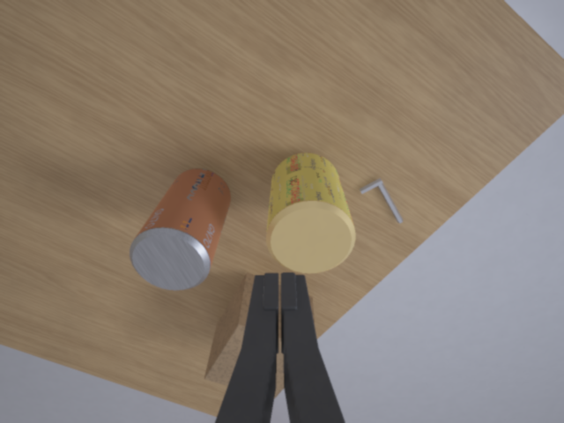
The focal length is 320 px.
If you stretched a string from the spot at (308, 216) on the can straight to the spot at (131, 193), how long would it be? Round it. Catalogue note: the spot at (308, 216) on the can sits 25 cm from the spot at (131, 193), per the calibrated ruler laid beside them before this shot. 25 cm
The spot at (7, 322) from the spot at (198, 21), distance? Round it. 57 cm
